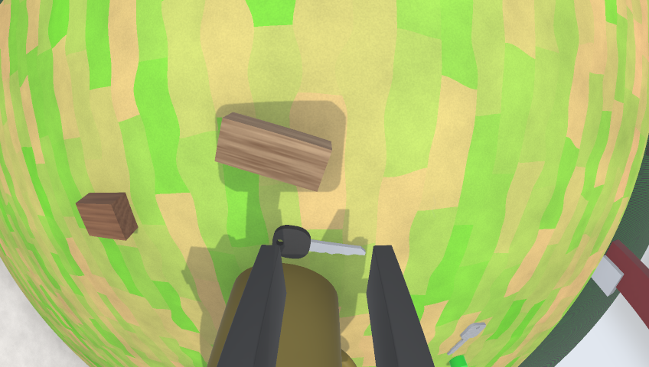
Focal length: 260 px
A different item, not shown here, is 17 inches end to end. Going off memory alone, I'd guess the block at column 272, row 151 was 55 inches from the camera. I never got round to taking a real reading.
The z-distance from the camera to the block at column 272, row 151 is 4 inches.
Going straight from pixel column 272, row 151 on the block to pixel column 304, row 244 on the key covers 2 inches.
